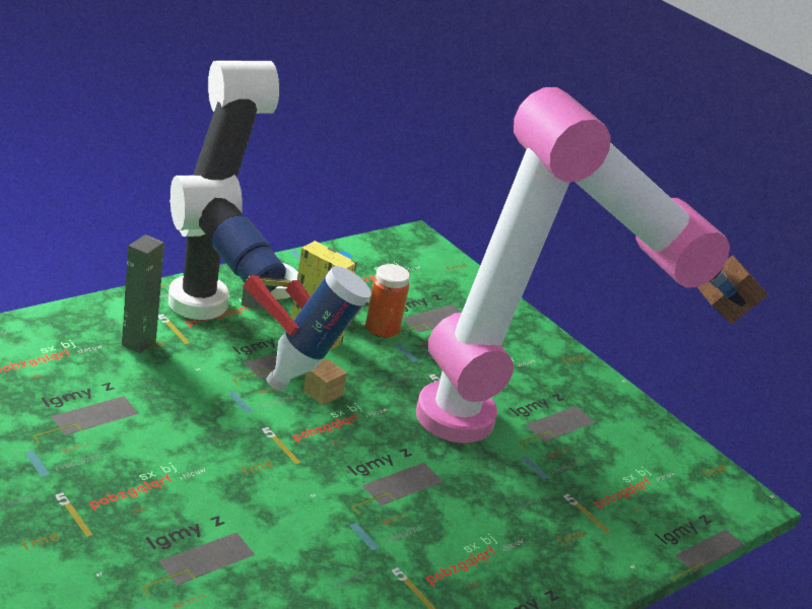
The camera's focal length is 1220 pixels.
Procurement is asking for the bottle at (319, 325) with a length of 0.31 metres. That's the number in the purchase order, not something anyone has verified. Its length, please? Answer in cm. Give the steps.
Distance ≈ 170.1 cm
Edges: (273, 387), (356, 275)
Apparent span = √((356 − 273)² + (387 − 275)²) = 139 px
Physical span = distance × apparent span ÷ focal length = 170.1 × 139 ÷ 1220 = 19.4 cm
